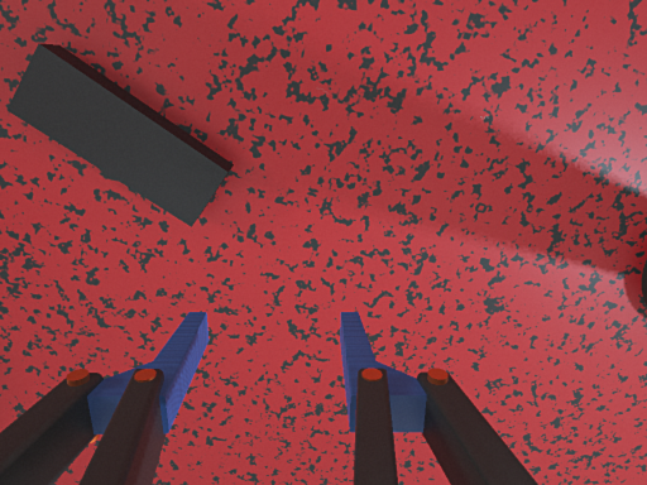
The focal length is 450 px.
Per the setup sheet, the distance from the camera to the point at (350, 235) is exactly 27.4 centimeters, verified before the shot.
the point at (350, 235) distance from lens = 27.4 centimeters.
